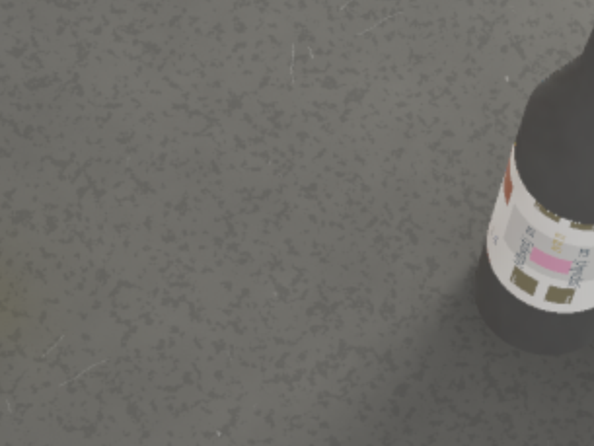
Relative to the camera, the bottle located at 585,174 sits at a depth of 4 feet.
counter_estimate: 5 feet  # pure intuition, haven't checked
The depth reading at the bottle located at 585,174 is 4 feet.
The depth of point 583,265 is 4 feet.
